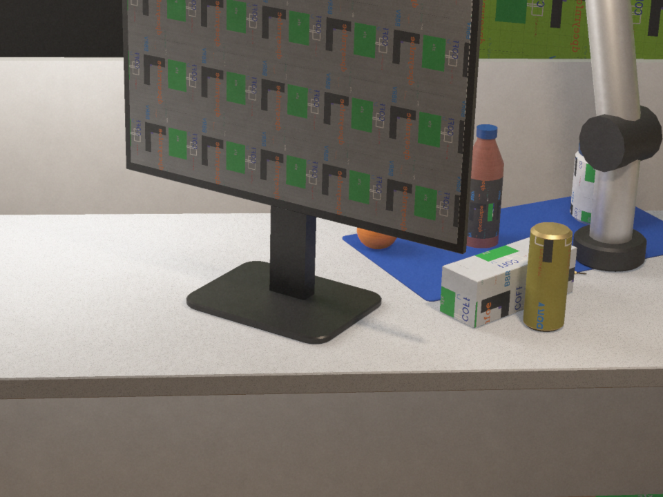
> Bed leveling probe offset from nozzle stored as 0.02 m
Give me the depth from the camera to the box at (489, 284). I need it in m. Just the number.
1.98
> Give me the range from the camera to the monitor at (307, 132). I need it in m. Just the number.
1.93
